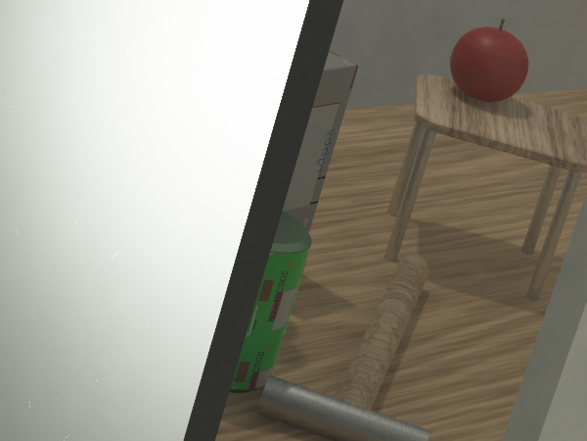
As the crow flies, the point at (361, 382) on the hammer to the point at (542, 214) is 422 mm.
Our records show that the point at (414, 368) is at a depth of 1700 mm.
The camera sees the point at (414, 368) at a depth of 1700 mm.
